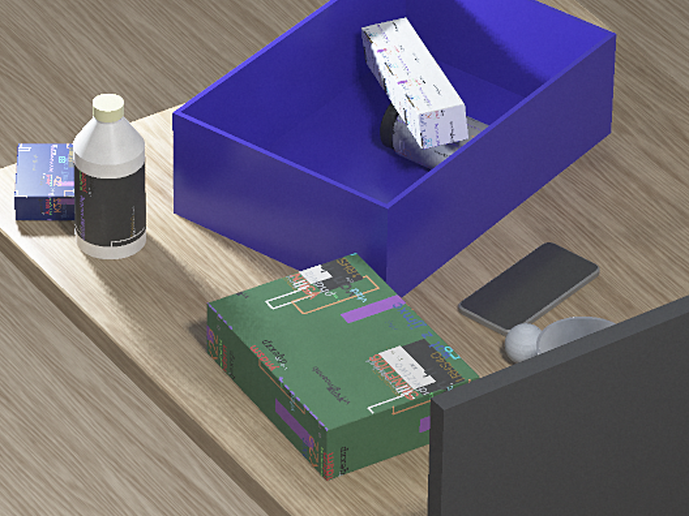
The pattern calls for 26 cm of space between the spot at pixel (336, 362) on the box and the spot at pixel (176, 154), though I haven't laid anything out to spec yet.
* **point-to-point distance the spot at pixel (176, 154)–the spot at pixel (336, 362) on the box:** 35 cm
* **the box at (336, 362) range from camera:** 449 cm
